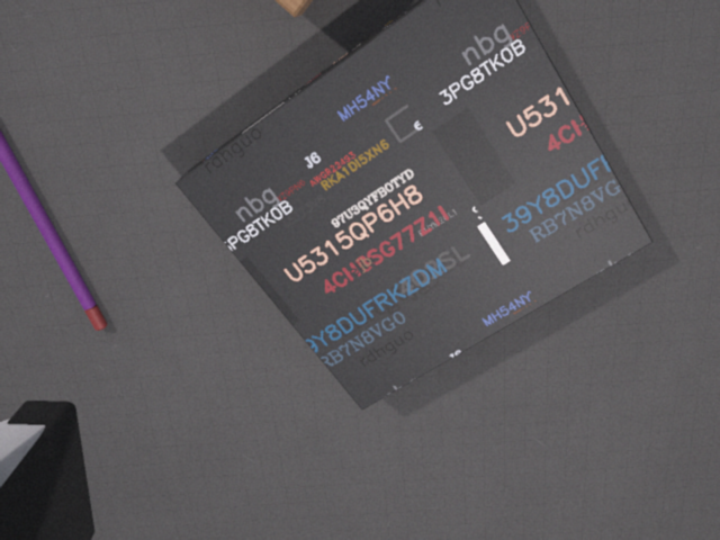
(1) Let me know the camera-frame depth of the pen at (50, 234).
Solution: The pen at (50, 234) is at a depth of 36 centimetres.
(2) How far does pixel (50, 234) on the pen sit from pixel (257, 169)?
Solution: The straight-line distance between pixel (50, 234) on the pen and pixel (257, 169) is 12.9 centimetres.
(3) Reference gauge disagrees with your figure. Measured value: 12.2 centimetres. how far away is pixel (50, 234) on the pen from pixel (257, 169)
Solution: A string stretched from pixel (50, 234) on the pen to pixel (257, 169) would measure 12.2 centimetres.
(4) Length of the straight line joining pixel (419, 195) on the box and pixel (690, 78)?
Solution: The Euclidean distance from pixel (419, 195) on the box to pixel (690, 78) measures 14.1 centimetres.
